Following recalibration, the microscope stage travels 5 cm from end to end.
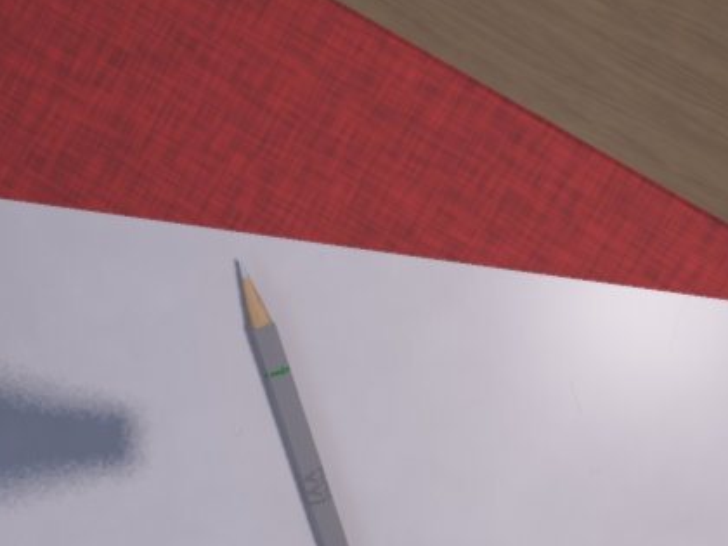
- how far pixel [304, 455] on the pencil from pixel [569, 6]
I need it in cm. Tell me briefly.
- Somewhere around 72.6 centimeters.
